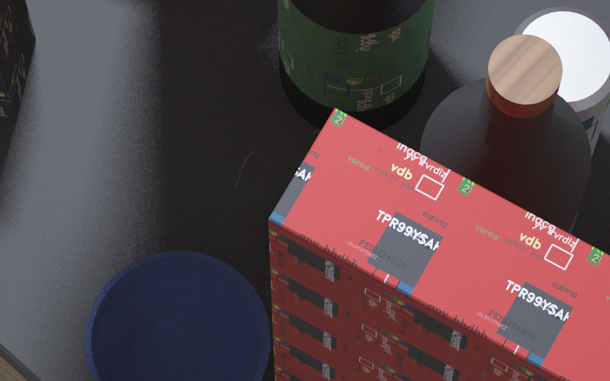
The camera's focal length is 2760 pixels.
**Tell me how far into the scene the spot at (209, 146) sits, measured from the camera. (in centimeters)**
141.5

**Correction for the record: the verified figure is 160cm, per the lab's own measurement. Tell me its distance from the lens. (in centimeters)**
160

